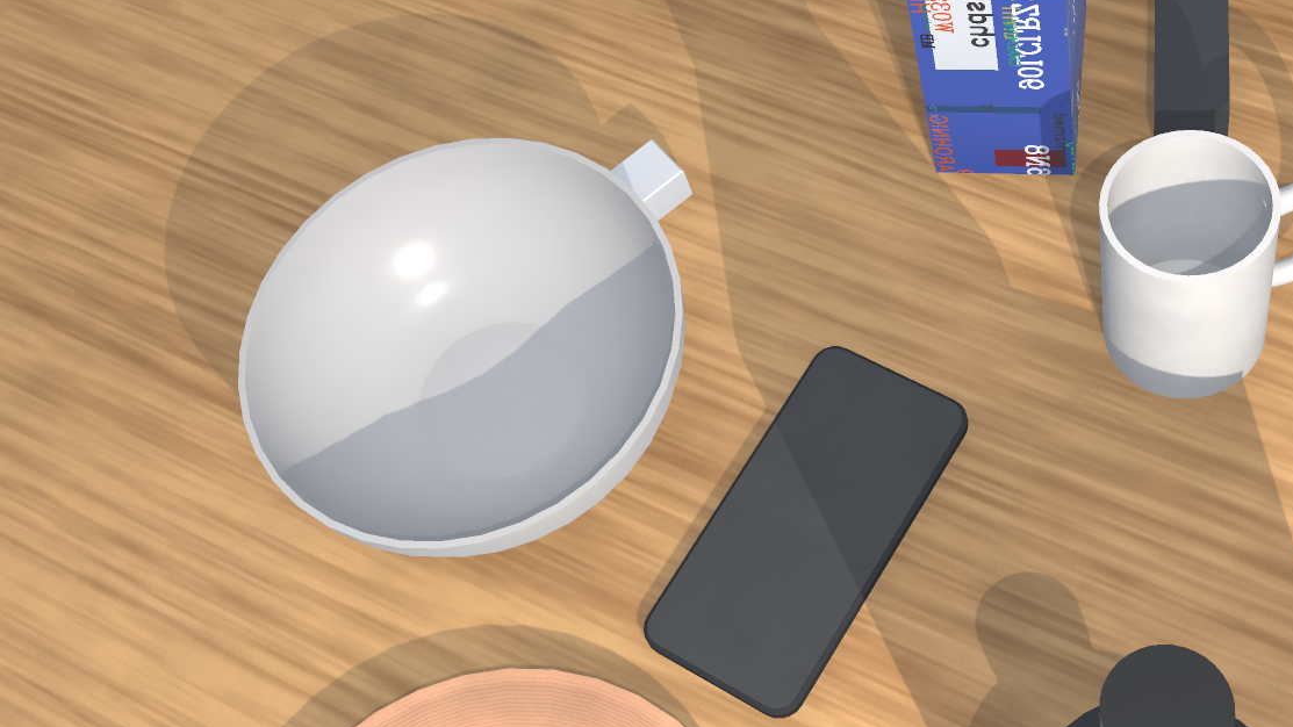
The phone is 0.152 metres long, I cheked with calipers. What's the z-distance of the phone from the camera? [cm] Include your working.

True size = 15.2 cm, as given
Endpoints: (710, 683), (898, 373)
Apparent size = √((898 - 710)² + (683 - 373)²) = 363 px
Focal length ≈ 1940 px
Distance = focal length · true size / apparent size = 1940 · 15.2 / 363 = 81.2 cm
